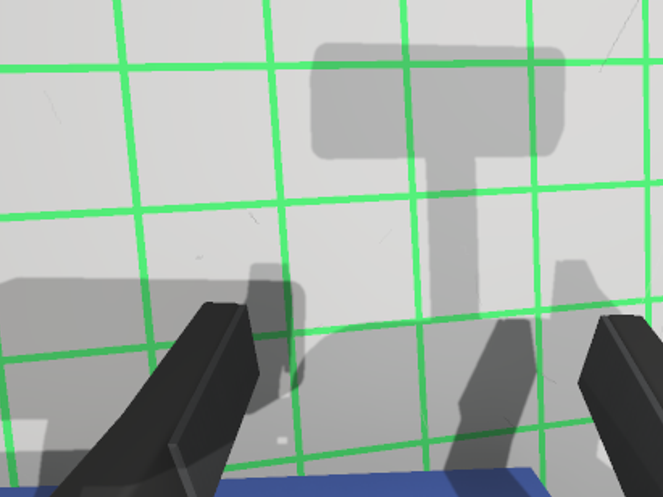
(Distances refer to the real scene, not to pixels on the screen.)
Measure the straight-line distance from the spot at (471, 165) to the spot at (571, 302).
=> Around 5.6 cm, point to point.
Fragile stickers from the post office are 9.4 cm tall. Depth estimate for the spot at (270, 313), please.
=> I'd estimate 13.5 cm.
